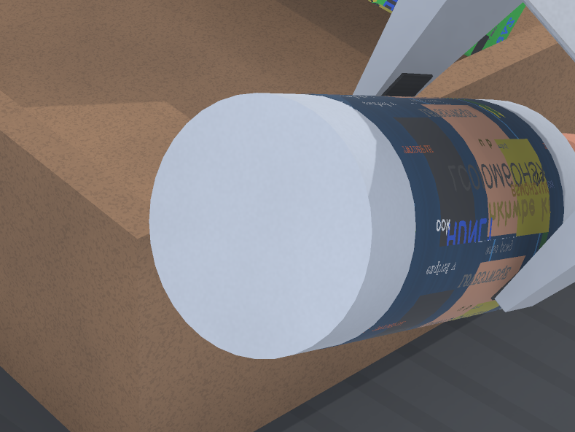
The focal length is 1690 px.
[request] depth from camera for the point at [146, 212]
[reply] approximately 0.355 m
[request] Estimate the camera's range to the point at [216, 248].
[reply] approximately 0.288 m
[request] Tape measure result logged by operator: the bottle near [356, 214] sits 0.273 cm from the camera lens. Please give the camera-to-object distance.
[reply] About 0.273 m, going by the photo. Is 0.273 cm a typo?
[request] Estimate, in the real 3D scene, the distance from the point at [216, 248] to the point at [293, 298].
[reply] approximately 0.017 m
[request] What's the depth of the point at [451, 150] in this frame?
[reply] approximately 0.303 m
